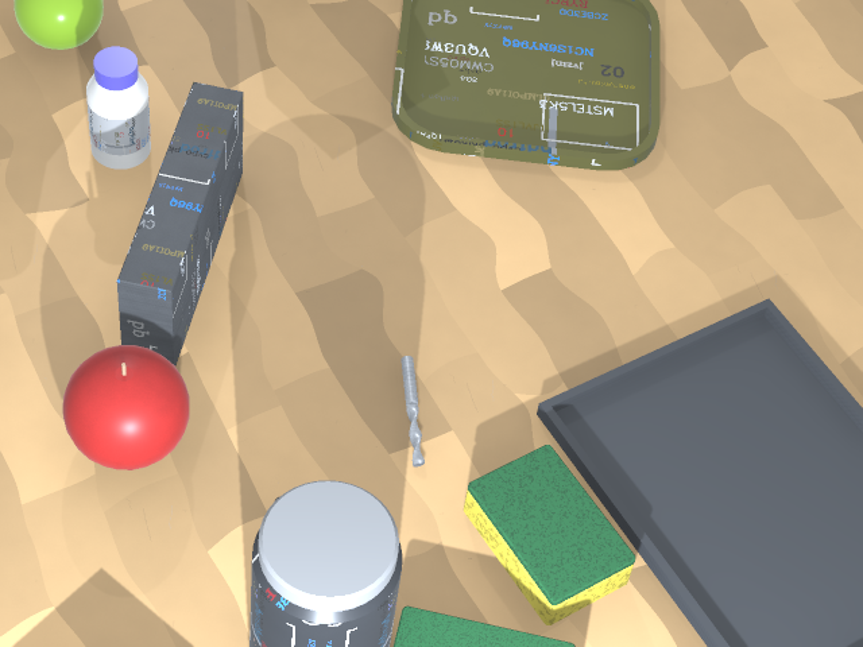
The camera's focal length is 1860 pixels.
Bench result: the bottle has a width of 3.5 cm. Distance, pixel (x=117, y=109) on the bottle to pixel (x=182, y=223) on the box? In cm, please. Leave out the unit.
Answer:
11.2
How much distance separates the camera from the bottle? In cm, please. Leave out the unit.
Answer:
107.9
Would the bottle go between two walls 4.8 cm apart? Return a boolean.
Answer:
true
